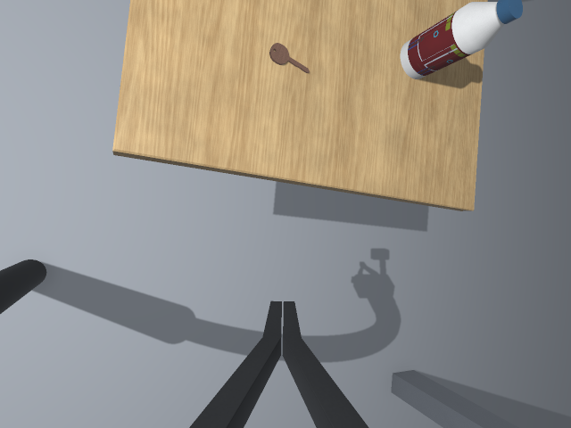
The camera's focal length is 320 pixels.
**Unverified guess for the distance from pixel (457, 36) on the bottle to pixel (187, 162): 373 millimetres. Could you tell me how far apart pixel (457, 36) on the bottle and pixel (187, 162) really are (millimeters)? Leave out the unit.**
378

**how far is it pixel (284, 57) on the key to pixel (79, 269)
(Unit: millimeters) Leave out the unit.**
1053

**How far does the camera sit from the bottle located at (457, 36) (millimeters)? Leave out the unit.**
415

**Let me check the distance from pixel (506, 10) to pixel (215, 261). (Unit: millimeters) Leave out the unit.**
1150

